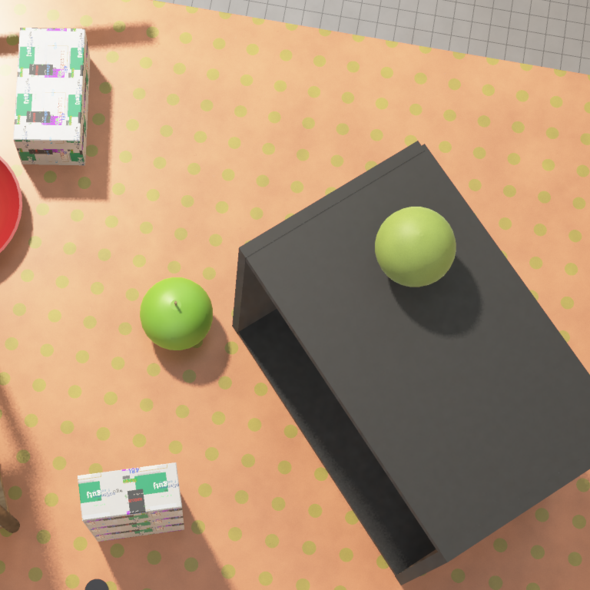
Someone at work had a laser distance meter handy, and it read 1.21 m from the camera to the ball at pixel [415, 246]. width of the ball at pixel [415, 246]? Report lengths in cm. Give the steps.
Distance = 121.0 cm (from the question)
Endpoints: (379, 264), (451, 229)
Size in the image = √((451 - 379)² + (264 - 229)²) = 80 px
Focal length ≈ 1380 px
Actual size = distance · size in the image / focal length = 121.0 · 80 / 1380 = 7.0 cm
